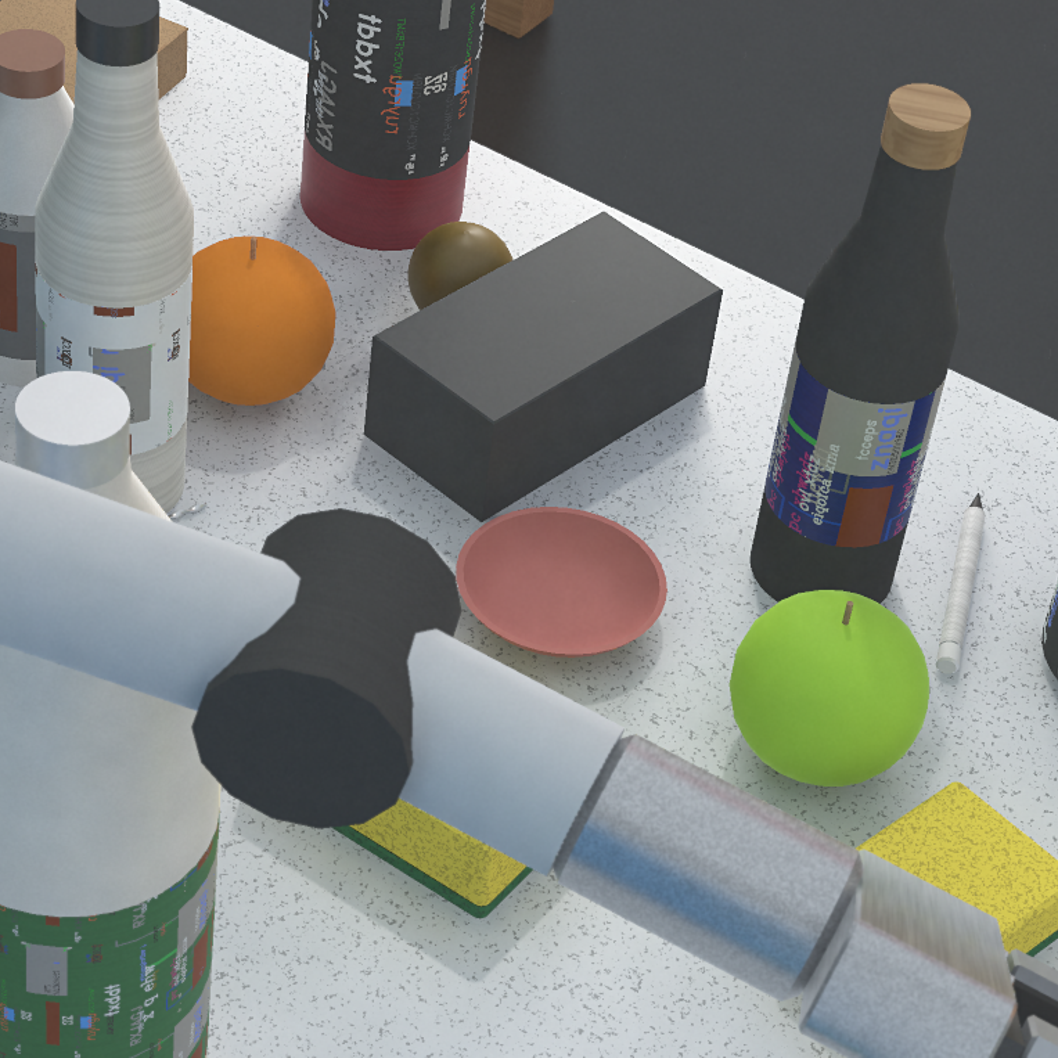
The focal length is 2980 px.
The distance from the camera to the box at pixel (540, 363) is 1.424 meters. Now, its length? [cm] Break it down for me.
Depth = 142.4 cm (as stated)
Edges: (389, 452), (690, 268)
Size in pixels = √((690 - 389)² + (452 - 268)²) = 353 px
True size = depth · size in pixels / focal length = 142.4 · 353 / 2980 = 16.9 cm
